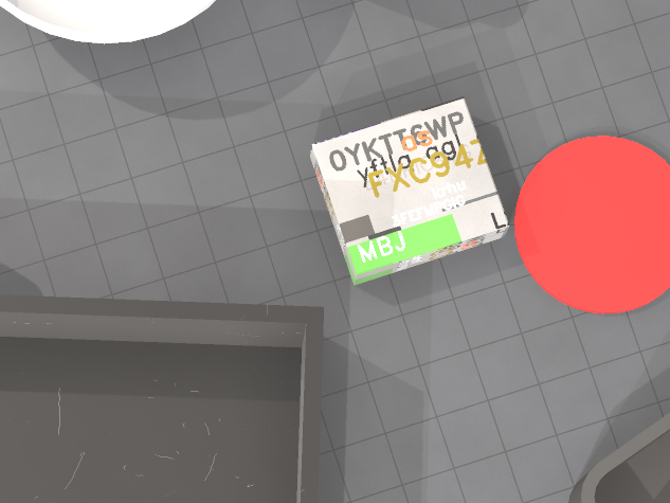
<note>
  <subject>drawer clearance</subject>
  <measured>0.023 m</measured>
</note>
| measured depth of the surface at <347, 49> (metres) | 1.4 |
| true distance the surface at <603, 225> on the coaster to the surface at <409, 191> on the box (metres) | 0.1 |
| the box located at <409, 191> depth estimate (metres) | 1.4 |
